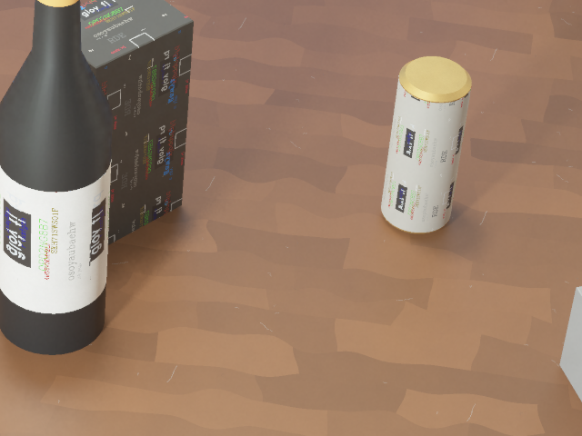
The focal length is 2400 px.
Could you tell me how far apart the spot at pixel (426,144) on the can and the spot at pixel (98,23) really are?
26 cm
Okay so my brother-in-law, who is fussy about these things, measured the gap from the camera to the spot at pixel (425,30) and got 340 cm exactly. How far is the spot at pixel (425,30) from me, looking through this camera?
340 cm
